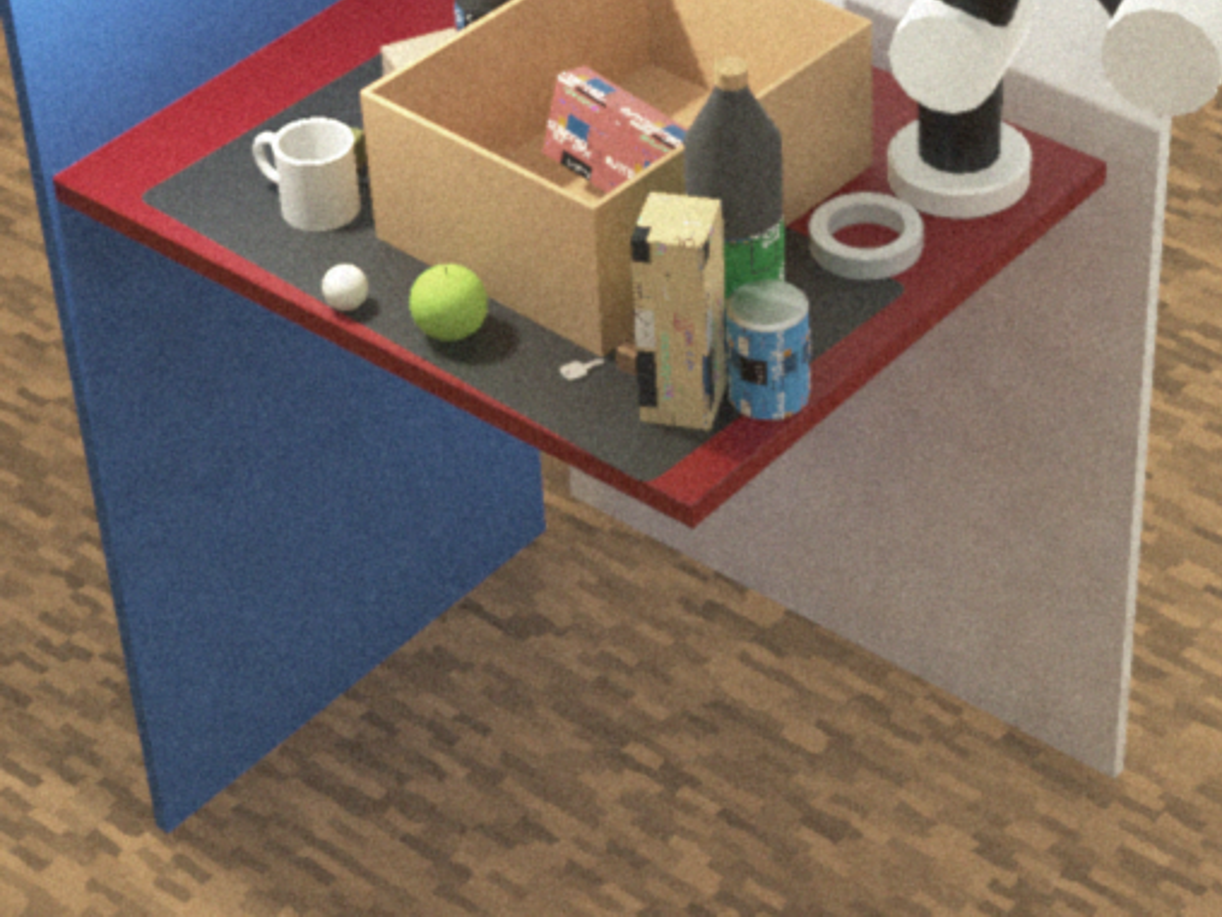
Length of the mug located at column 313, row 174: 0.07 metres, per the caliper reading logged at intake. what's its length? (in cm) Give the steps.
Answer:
Physical size = 7.0 cm, as given
So the length is 7.0 cm.
